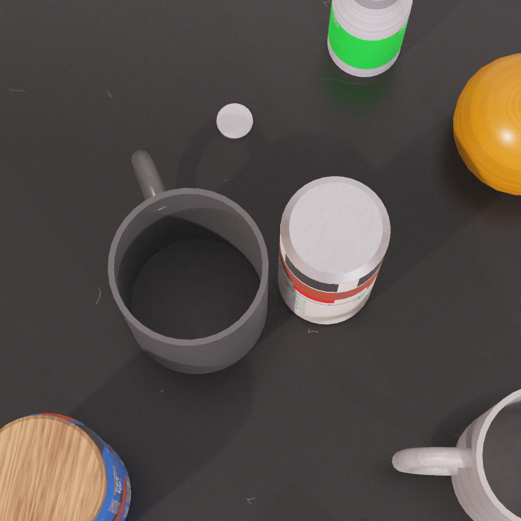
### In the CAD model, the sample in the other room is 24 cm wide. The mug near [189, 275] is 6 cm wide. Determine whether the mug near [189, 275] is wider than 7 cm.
No

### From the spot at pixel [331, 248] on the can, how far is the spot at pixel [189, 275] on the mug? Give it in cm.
Straight line: 11 cm.

